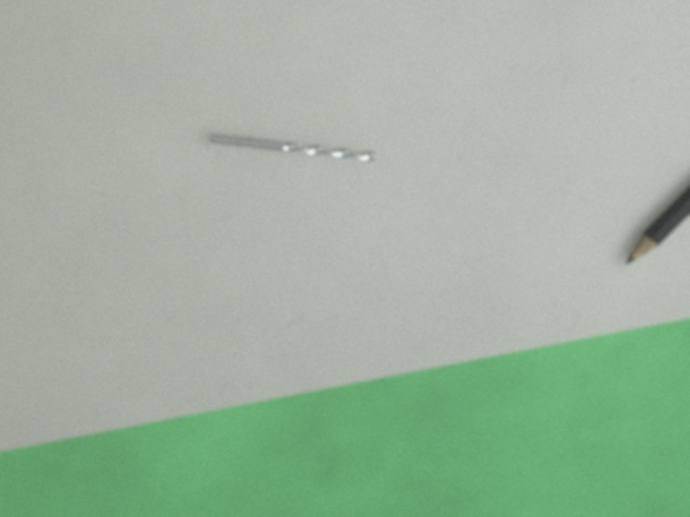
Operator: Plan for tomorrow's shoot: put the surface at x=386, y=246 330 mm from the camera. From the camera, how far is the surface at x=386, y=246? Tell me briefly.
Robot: Depth: 361 mm.
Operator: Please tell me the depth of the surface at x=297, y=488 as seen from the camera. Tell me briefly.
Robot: Estimated at 398 mm.
